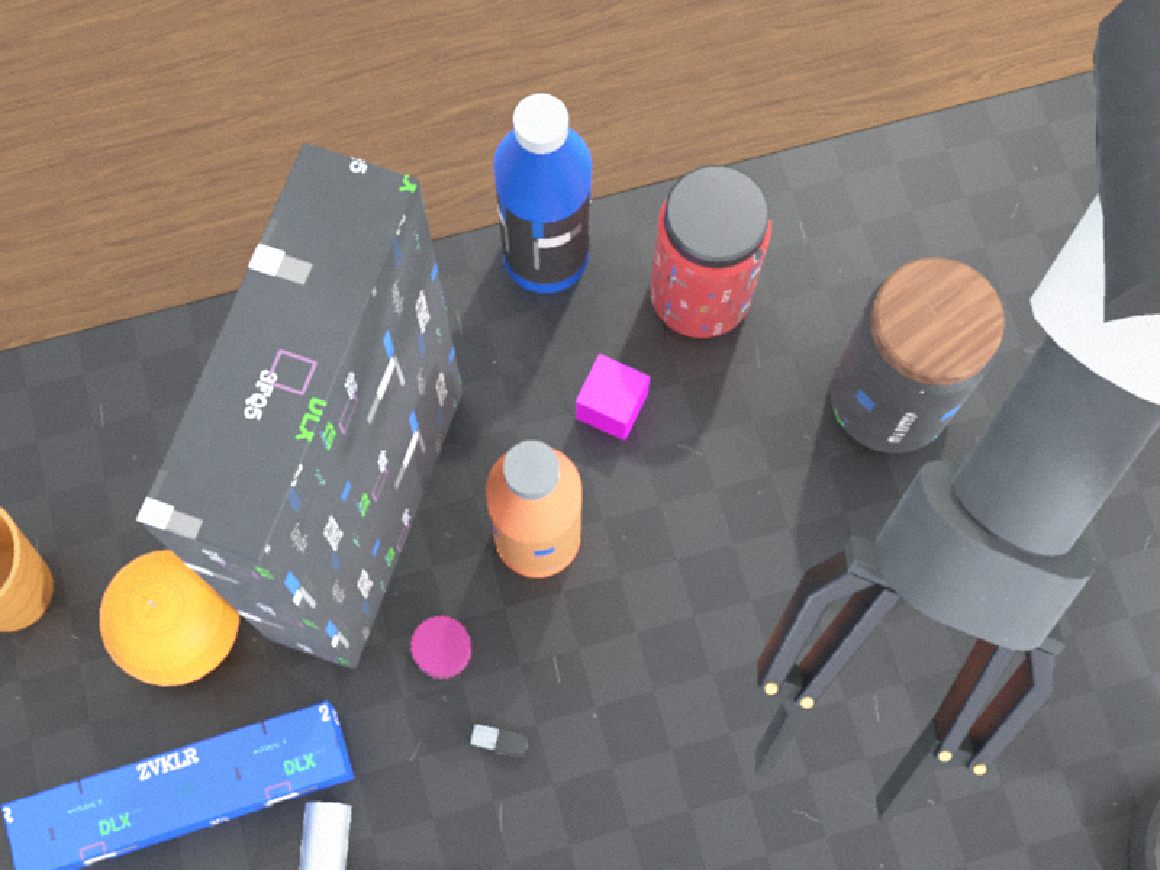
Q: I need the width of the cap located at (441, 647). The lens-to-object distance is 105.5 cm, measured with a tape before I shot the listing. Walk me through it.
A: Depth = 105.5 cm (from the question)
Edges: (414, 654), (469, 640)
Apparent span = √((469 - 414)² + (654 - 640)²) = 57 px
Focal length ≈ 1560 px
Real span = depth × apparent span / focal length = 105.5 × 57 / 1560 = 3.9 cm
